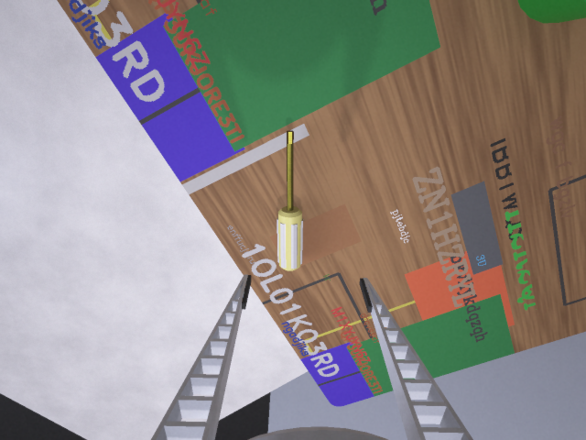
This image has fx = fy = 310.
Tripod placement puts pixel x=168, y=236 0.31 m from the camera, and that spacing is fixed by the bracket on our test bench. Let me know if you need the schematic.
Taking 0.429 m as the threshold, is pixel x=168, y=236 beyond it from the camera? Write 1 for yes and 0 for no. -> 0
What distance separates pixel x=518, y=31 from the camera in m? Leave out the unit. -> 0.235
